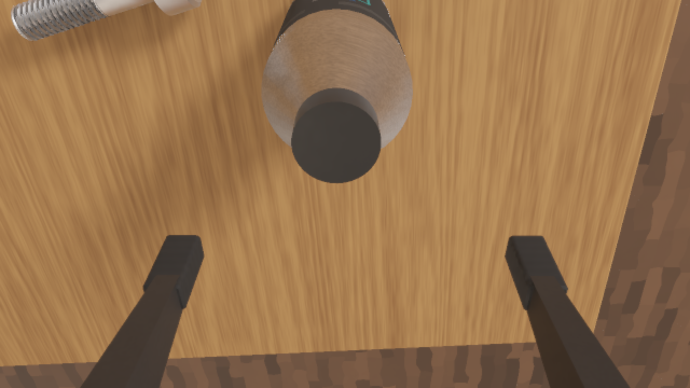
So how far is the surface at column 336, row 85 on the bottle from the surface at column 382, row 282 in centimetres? Straight line: 24.7 cm.
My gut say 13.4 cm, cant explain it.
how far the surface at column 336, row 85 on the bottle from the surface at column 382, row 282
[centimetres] That's roughly 24.7 cm.
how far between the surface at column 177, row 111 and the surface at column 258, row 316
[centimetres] Estimated: 18 cm.
